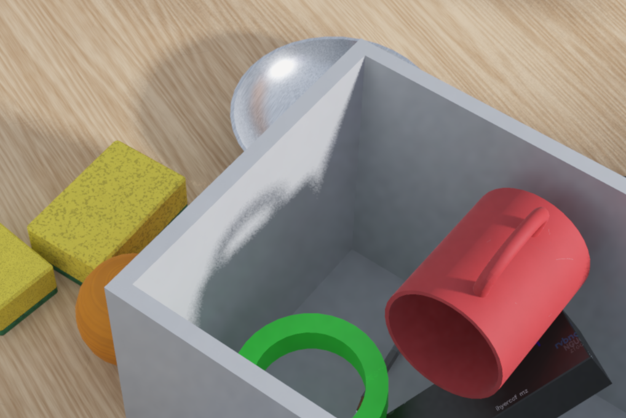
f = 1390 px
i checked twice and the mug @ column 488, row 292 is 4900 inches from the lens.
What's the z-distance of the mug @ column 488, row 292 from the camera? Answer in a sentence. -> I think there's been a mix-up: it looks like 32.4 inches, not 4900 inches.
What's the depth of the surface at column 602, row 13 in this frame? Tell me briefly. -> Maybe 50.5 inches.
